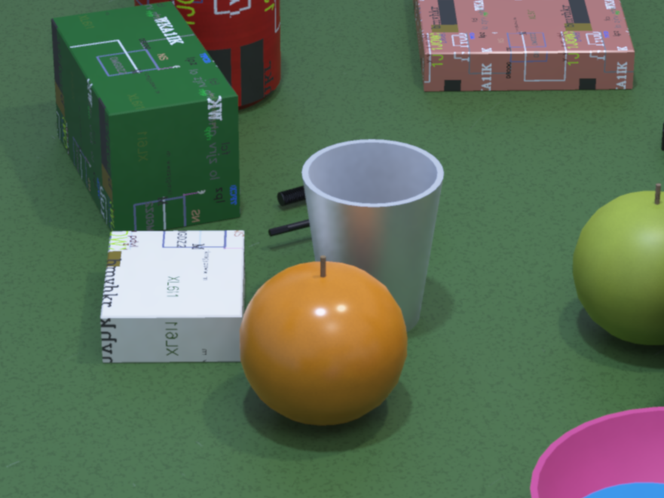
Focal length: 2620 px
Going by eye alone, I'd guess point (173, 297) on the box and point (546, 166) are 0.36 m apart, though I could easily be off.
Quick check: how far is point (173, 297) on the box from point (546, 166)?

0.27 m

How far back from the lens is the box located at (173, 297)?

1.25 m

